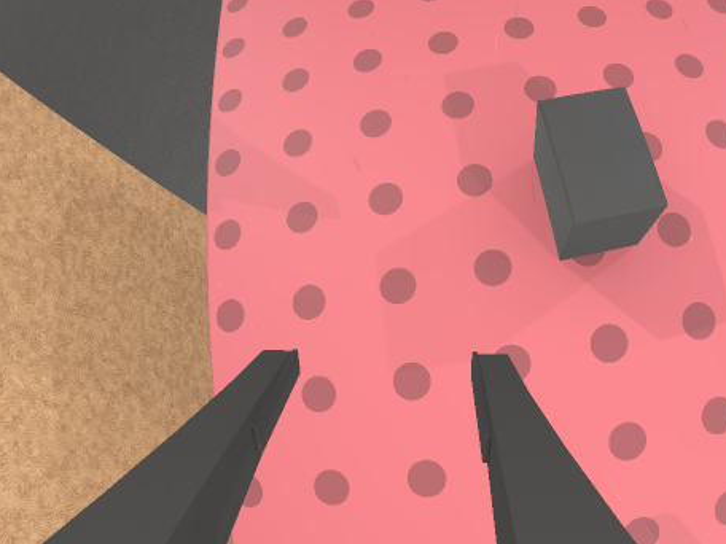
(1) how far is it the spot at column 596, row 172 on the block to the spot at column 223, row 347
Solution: 0.151 m
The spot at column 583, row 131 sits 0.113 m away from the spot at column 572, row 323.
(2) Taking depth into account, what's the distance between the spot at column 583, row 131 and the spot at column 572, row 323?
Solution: 0.113 m
